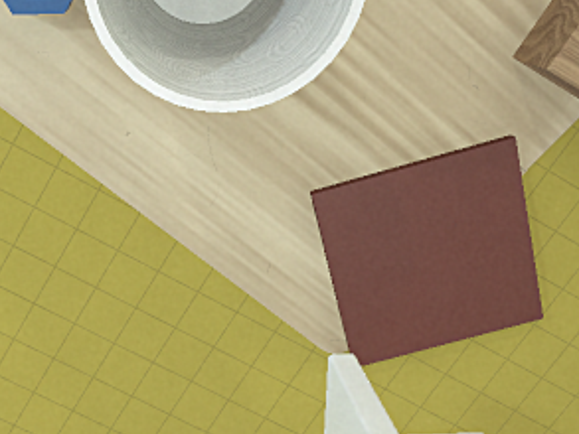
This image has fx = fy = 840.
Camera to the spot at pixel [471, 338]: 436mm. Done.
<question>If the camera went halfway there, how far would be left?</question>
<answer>218mm.</answer>
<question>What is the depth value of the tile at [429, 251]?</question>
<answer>Roughly 409mm.</answer>
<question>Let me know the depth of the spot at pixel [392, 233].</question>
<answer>Roughly 403mm.</answer>
